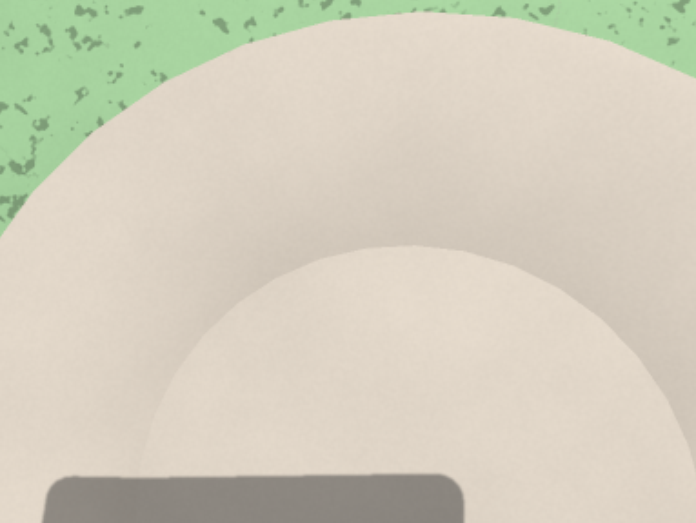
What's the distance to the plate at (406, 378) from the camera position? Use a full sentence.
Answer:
The plate at (406, 378) has a depth from the camera of 147 millimeters.
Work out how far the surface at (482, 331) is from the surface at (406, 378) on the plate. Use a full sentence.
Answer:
A straight line from the surface at (406, 378) on the plate to the surface at (482, 331) would be 14 millimeters long.
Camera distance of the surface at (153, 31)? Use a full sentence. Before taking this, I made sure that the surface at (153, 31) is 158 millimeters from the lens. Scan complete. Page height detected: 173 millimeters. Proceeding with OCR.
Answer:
The distance from the camera to the surface at (153, 31) is 158 millimeters.
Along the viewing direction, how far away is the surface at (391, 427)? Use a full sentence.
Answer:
Along the camera's viewing axis, the surface at (391, 427) is 147 millimeters out.
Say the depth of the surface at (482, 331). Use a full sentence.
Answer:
The distance from the camera to the surface at (482, 331) is 147 millimeters.
